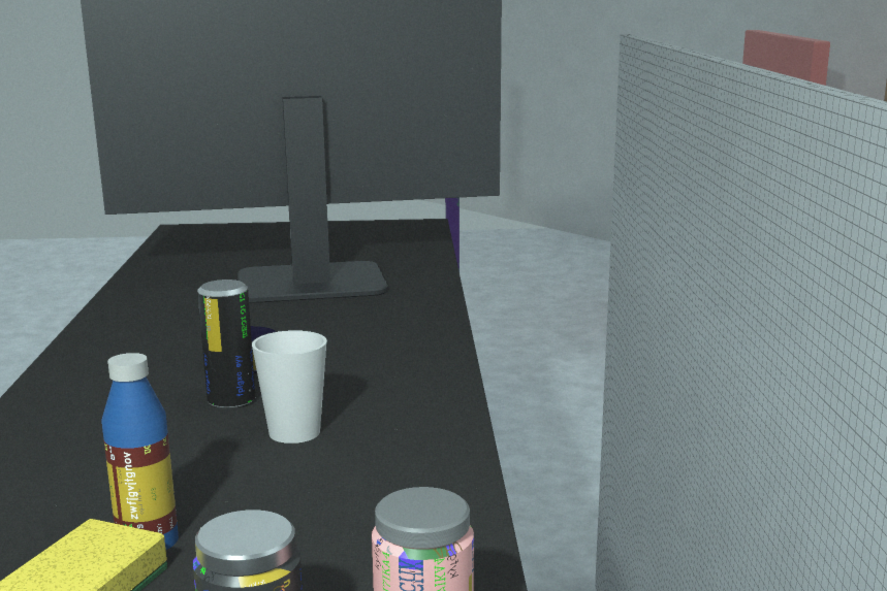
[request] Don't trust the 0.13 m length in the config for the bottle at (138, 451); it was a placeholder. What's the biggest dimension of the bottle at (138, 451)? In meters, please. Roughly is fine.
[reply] Approximately 0.14 m.
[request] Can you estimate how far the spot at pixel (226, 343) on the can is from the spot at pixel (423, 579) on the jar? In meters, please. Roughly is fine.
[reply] Approximately 0.51 m.
